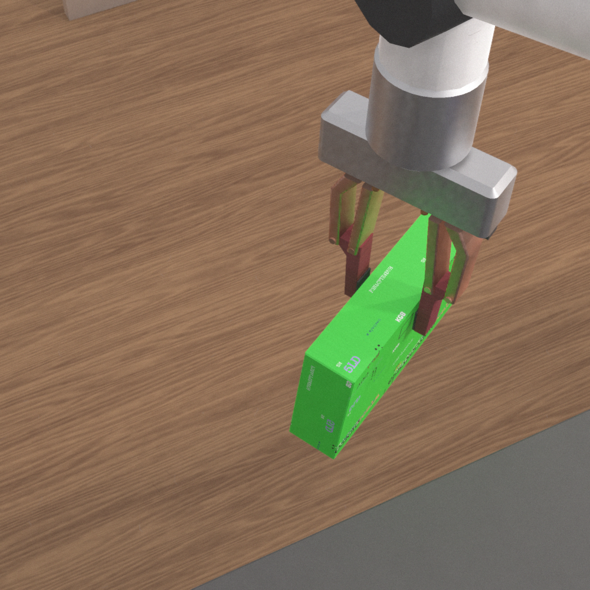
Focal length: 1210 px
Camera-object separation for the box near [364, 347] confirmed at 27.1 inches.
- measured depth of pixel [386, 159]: 24.3 inches
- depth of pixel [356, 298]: 27.9 inches
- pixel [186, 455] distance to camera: 69.9 inches
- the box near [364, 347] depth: 27.1 inches
